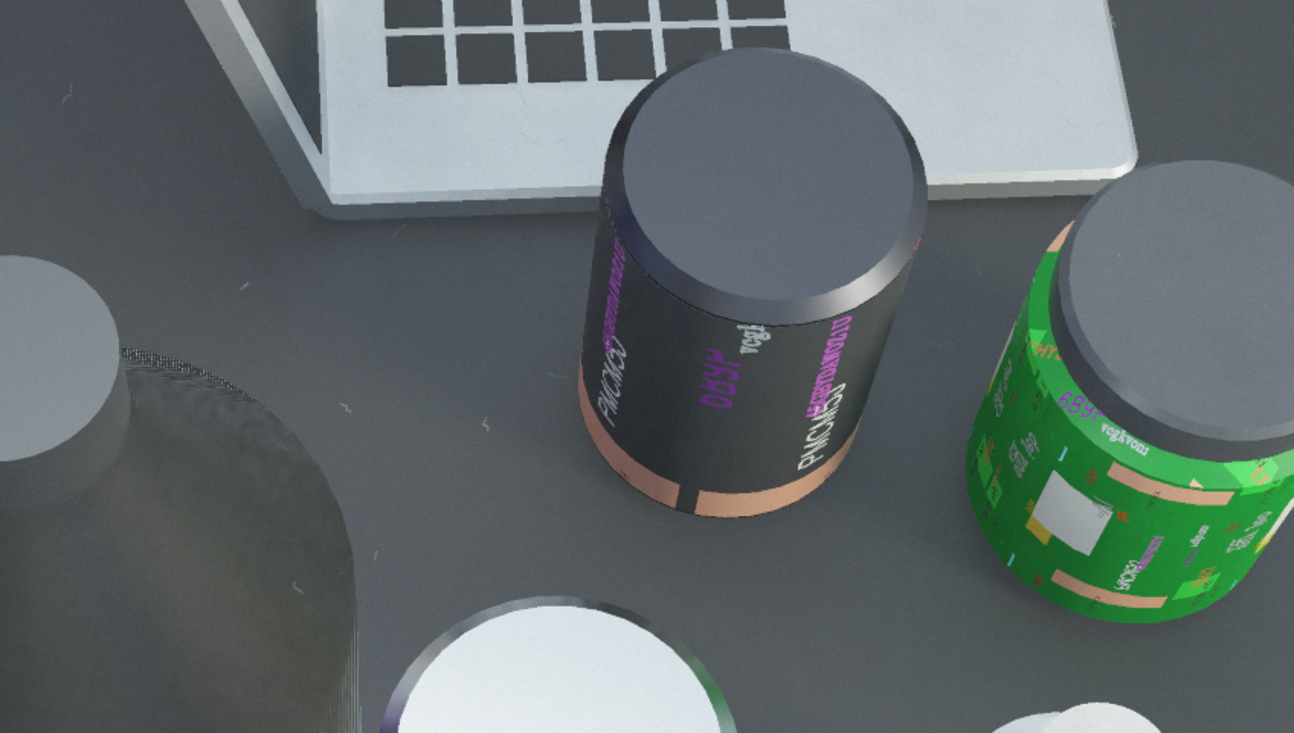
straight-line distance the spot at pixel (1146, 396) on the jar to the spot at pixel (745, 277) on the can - 9.2 cm
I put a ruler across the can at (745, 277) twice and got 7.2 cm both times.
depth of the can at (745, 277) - 59.8 cm
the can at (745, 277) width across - 7.2 cm
